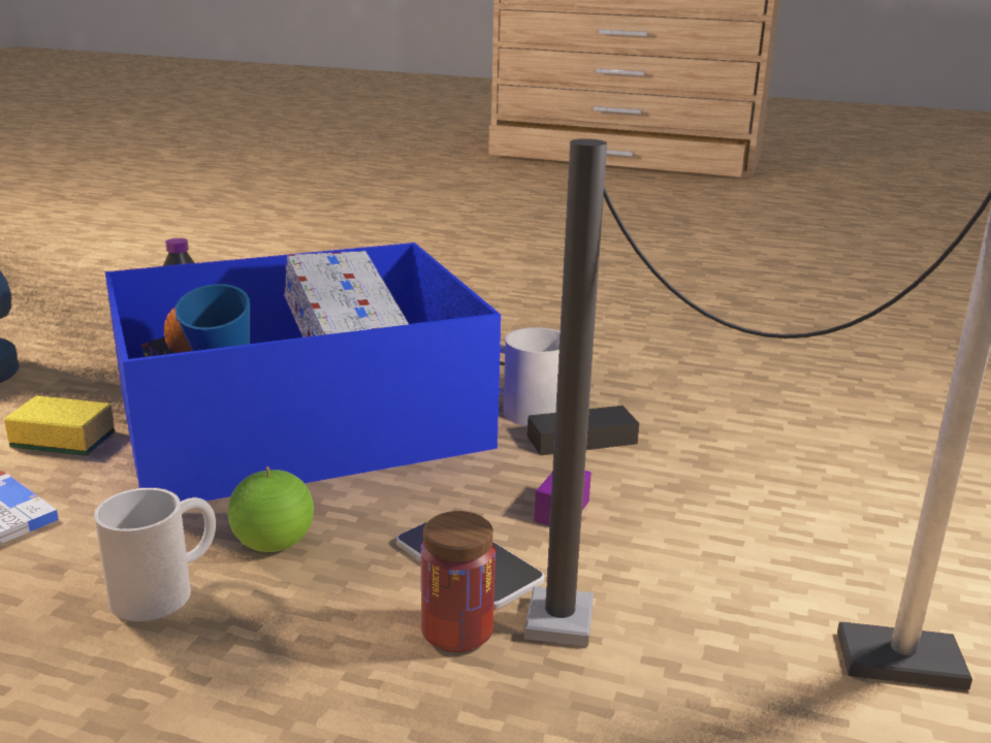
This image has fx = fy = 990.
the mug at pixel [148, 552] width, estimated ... 10 cm
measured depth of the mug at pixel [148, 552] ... 84 cm
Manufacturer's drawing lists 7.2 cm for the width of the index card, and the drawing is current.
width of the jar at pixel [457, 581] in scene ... 6 cm
